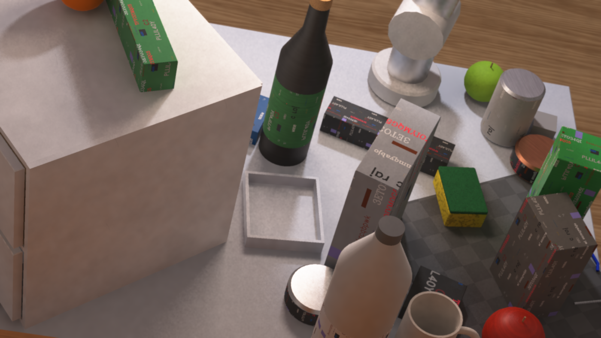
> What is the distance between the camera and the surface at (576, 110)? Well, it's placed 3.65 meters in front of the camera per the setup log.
3.65 meters
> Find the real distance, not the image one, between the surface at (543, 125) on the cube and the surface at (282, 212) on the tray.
0.52 meters
